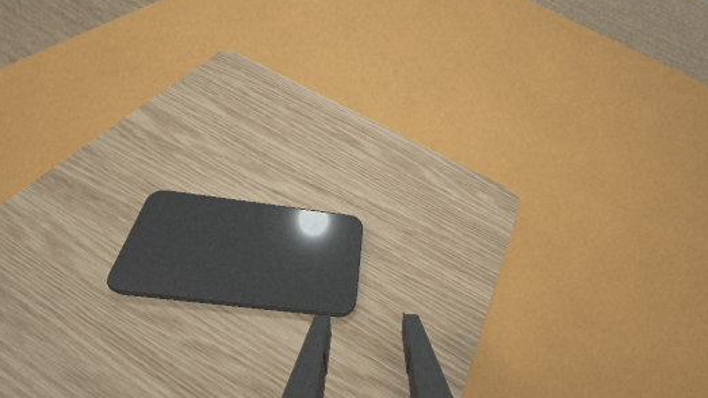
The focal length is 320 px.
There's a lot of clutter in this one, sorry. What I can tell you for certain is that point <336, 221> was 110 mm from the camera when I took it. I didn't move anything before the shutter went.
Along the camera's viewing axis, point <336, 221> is 110 mm out.
